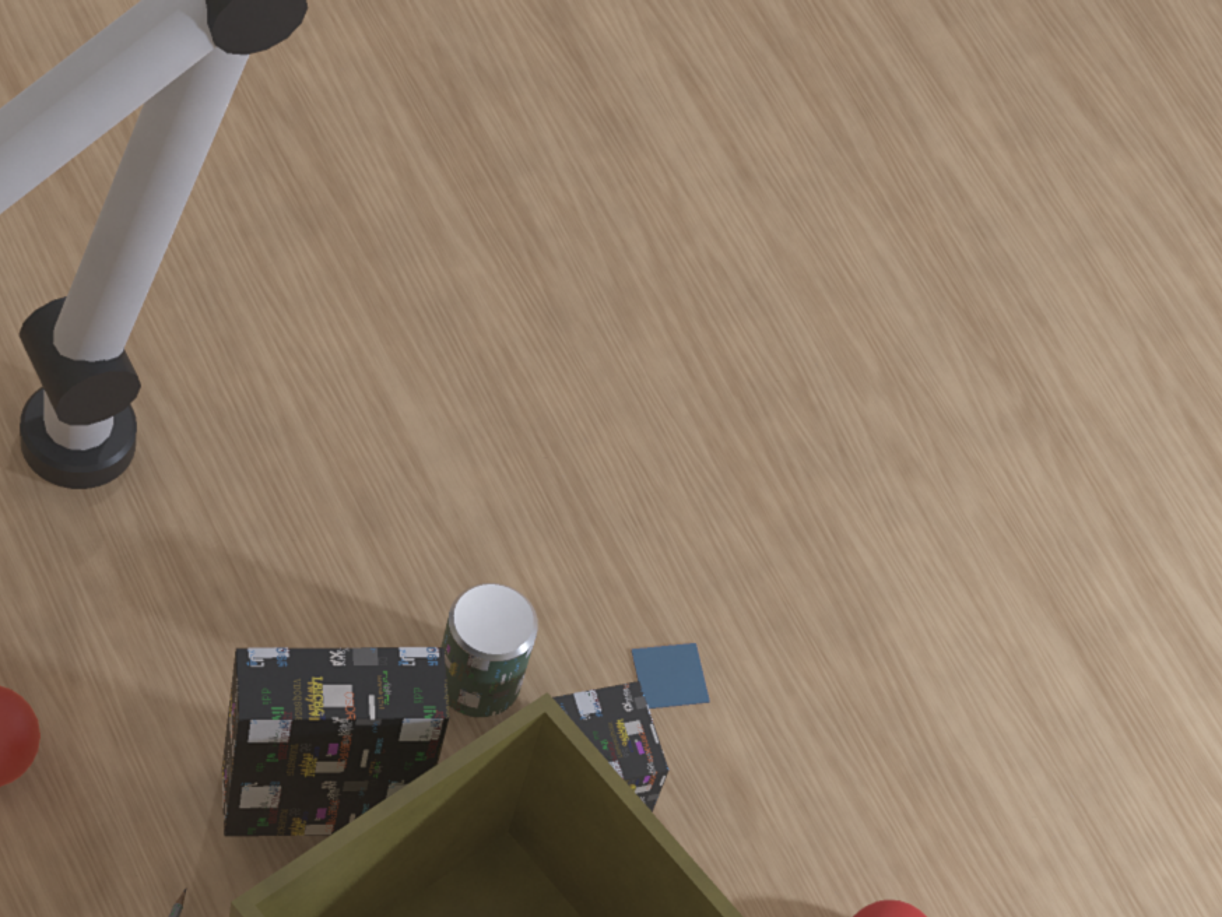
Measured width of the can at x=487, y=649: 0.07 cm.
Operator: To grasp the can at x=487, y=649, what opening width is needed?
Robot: Roughly 0.07 m. The 0.07 cm figure must have the wrong number or unit.
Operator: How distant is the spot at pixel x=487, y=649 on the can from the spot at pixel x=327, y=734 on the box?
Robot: 0.2 m
